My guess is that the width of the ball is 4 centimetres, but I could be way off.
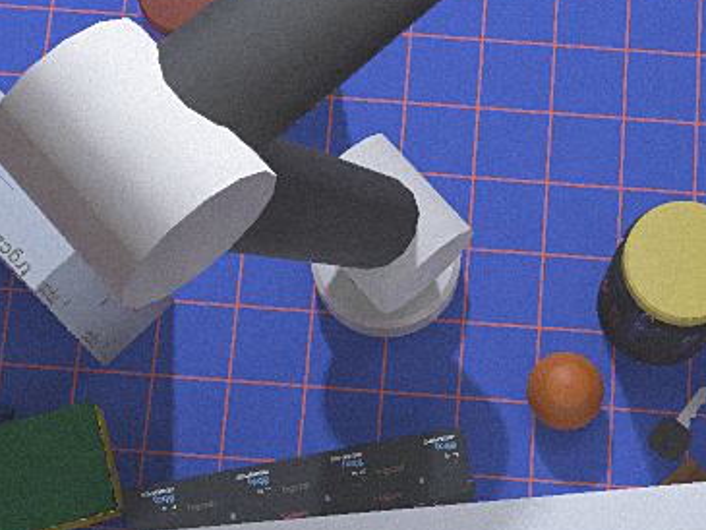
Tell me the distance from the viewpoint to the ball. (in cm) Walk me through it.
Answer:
True size ≈ 4.6 cm
Opposite edges: (527, 390), (602, 390)
Size in pixels = 602 − 527 = 75 px
Focal length ≈ 1700 px
Distance = focal length × true size ÷ size in pixels = 1700 × 4.6 ÷ 75 = 104.3 cm
